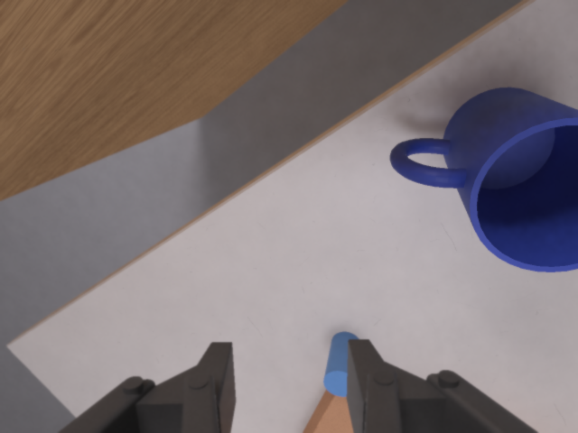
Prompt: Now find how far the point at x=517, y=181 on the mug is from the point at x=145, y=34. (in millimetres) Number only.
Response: 349

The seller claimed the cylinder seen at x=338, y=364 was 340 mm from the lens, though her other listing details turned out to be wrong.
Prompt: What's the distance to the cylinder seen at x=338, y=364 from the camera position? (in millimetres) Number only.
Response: 336

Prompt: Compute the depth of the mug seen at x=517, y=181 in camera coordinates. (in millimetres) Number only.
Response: 284

